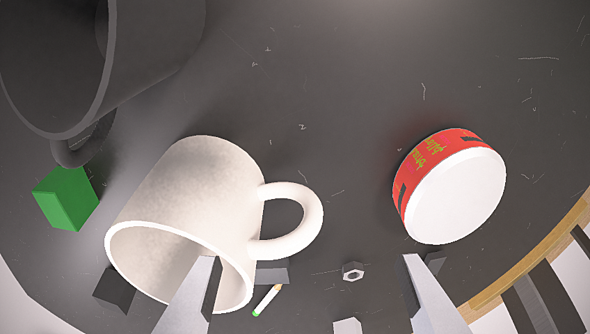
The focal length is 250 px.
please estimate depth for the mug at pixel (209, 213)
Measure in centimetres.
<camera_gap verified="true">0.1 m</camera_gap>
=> 10 cm
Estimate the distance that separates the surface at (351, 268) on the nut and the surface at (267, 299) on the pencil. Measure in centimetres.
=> 9.7 cm
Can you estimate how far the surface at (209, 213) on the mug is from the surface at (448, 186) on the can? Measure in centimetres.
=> 12.9 cm
